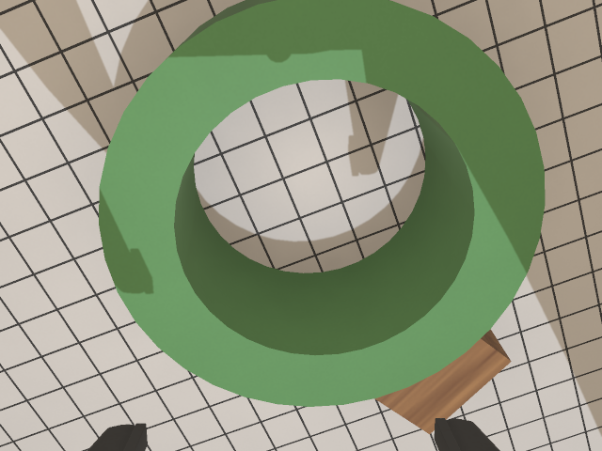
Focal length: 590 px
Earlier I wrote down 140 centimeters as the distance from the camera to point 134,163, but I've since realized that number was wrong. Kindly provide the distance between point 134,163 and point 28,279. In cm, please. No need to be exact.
approximately 9 centimeters
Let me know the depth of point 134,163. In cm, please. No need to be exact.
approximately 14 centimeters
